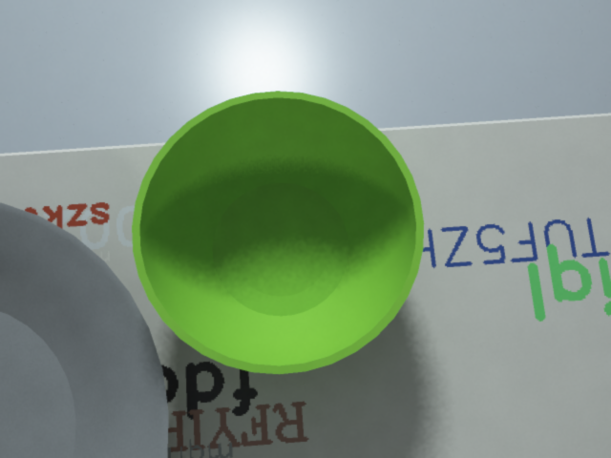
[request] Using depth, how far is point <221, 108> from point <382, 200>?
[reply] 3 inches.
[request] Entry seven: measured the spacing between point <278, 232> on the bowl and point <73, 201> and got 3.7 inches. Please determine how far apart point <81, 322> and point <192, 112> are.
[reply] 41.2 inches.
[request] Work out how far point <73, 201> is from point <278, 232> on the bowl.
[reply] 3.7 inches.
